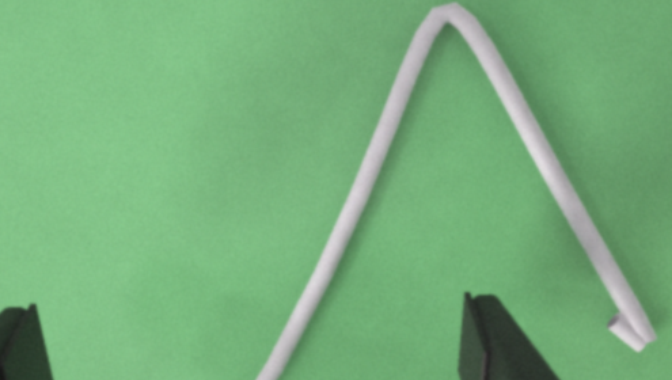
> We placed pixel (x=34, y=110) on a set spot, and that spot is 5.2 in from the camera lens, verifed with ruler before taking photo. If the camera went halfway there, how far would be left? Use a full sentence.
It works out to 2.6 in.
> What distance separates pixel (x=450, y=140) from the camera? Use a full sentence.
In camera coordinates, pixel (x=450, y=140) has a depth of 4.8 in.
